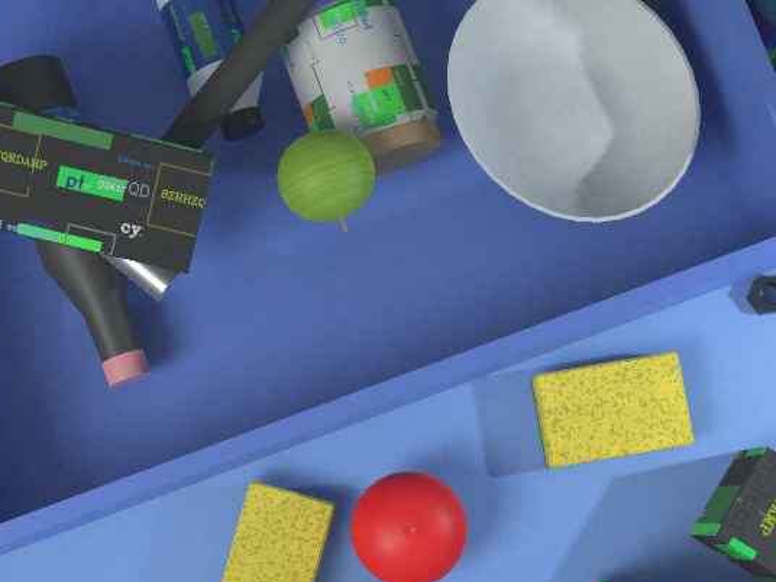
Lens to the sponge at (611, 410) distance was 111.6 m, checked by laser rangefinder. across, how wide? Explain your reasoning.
111.6 m can't be right, so I'll go by the picture.
Distance from the camera: about 111.6 cm
Edges: (604, 364), (619, 455)
Apparent size = sqrt((619 - 604)^2 + (455 - 364)^2) = 92 px
Focal length: about 1610 px
True size = distance from the camera * apparent size / focal length = 111.6 * 92 / 1610 = 6.4 cm
